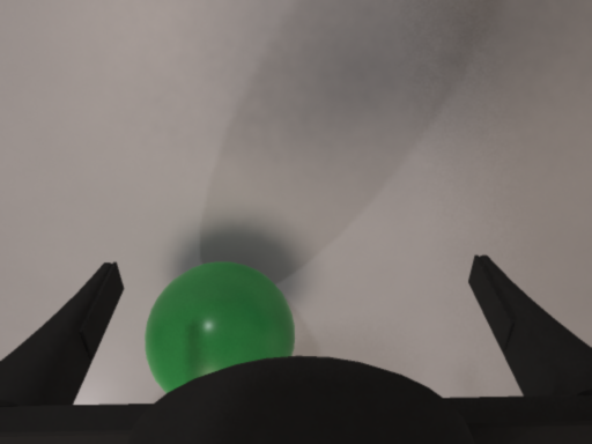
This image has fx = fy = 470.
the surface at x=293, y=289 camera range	24 centimeters.
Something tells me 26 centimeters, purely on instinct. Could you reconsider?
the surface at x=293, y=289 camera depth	24 centimeters.
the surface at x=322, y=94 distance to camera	18 centimeters.
